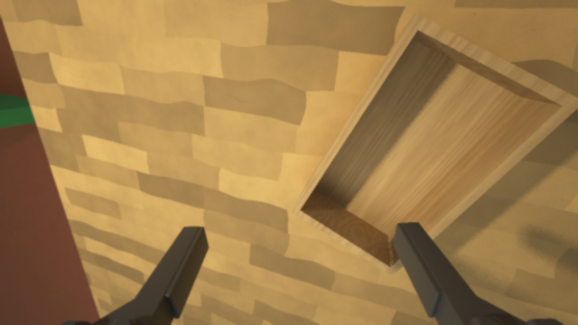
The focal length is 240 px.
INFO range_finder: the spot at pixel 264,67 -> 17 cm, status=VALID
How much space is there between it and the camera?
17 cm
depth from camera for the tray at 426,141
around 15.2 cm
